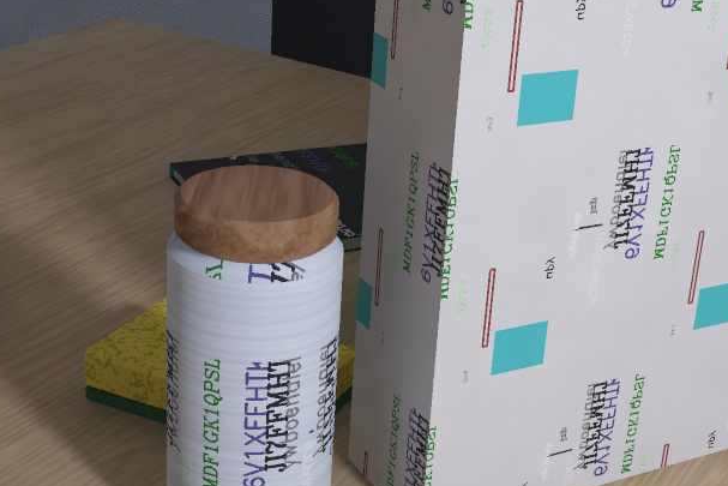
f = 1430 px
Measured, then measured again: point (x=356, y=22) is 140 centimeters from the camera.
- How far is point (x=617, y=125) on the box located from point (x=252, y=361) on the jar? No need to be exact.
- 16 centimeters
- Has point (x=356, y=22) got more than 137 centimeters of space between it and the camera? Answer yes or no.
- yes
